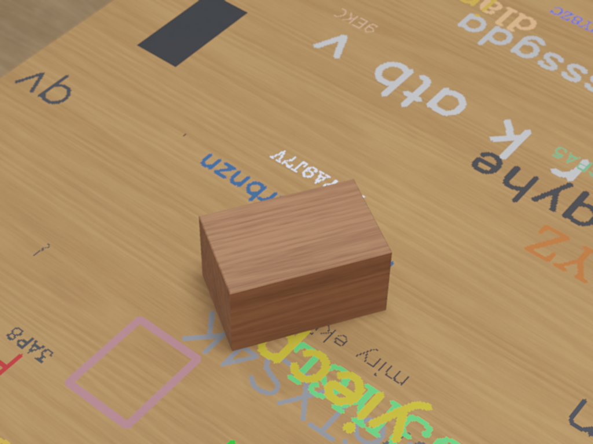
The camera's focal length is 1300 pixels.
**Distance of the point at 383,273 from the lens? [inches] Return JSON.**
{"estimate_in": 15.4}

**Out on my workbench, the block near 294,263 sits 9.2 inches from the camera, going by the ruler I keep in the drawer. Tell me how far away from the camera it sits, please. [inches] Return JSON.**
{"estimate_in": 9.2}

